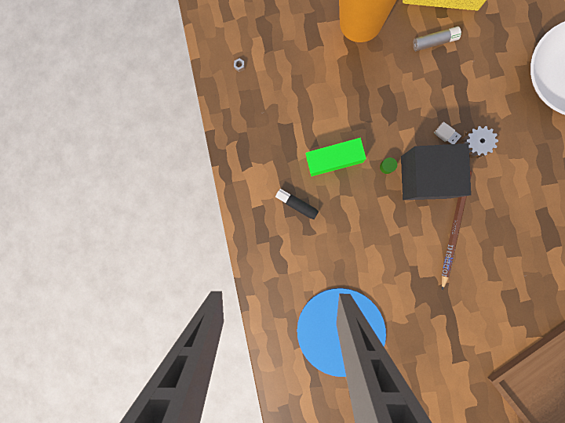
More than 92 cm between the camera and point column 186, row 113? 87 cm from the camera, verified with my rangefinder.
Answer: no
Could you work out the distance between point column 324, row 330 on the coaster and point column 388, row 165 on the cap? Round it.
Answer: about 16 cm
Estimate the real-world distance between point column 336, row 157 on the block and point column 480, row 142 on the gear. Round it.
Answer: about 13 cm
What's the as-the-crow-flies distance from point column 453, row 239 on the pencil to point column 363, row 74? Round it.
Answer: about 17 cm
